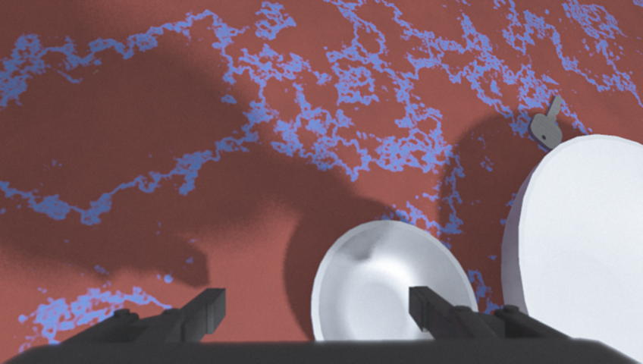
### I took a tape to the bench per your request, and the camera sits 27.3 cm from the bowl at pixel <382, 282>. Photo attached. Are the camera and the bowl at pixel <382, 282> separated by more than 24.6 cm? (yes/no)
Yes.

